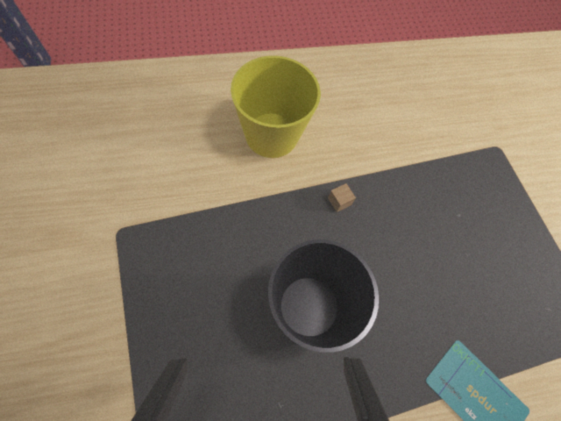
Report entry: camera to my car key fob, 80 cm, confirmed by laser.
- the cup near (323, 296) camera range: 36 cm
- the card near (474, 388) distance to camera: 34 cm
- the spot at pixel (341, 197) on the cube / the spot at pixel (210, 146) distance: 16 cm
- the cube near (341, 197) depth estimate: 39 cm
